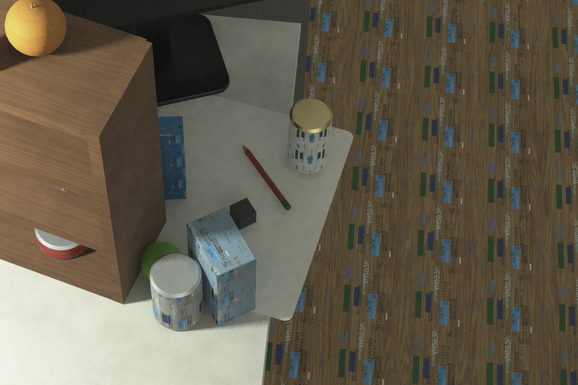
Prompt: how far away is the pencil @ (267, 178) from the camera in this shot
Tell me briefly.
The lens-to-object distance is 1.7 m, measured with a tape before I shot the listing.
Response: Depth: 1.7 m.

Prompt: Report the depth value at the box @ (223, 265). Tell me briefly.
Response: The depth is 1.5 m.

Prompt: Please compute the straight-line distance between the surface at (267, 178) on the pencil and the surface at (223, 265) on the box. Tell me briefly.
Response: I get 0.23 m.

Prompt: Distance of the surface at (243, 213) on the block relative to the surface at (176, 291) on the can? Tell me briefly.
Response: 0.17 m

